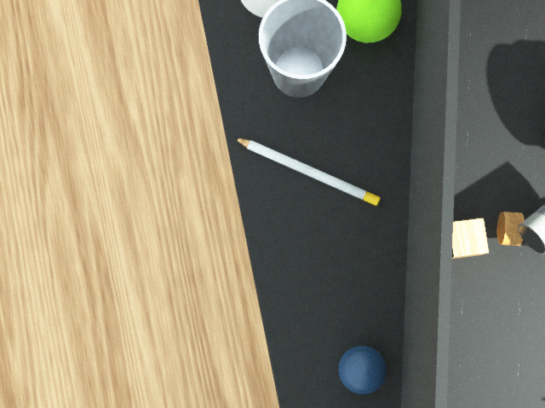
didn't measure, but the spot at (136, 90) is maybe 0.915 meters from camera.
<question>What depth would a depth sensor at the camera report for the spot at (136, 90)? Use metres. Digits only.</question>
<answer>1.724</answer>
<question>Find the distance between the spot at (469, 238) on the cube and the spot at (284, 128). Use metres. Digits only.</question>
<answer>0.202</answer>
